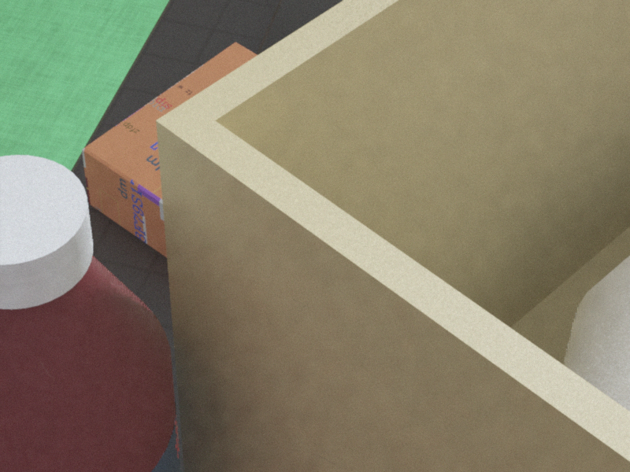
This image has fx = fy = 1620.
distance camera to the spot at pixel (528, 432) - 291 mm
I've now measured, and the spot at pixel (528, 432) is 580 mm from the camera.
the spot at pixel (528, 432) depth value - 580 mm
